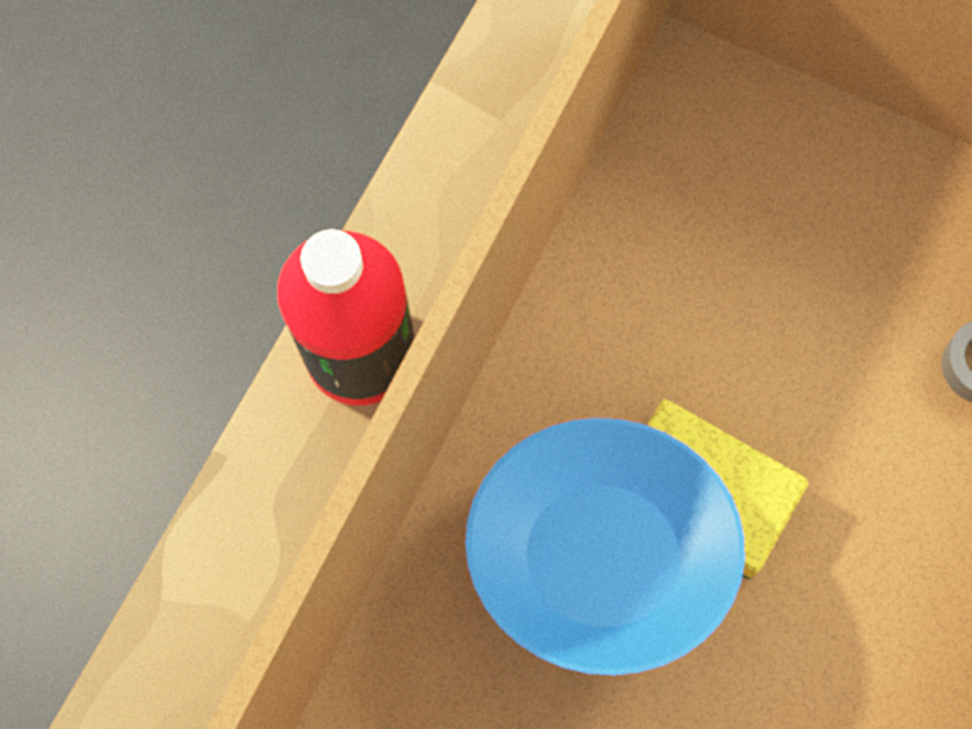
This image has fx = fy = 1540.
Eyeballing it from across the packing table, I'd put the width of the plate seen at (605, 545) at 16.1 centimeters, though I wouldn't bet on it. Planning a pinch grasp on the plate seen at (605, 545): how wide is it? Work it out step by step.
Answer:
Distance ≈ 84.3 cm
Edges: (467, 545), (743, 545)
Size in pixels = 743 − 467 = 276 px
True size = distance × size in pixels / focal length = 84.3 × 276 / 1540 = 15.1 cm
